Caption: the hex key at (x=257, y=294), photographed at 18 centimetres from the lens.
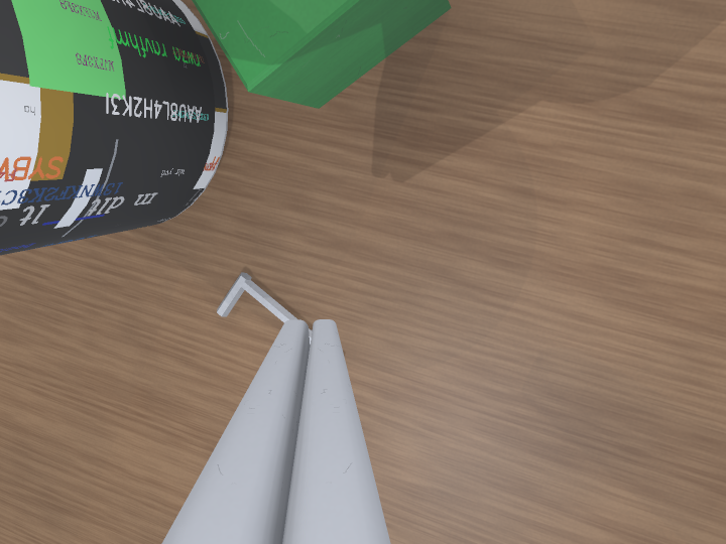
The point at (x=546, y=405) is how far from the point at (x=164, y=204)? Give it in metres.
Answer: 0.137 m
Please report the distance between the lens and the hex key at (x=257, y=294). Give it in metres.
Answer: 0.18 m
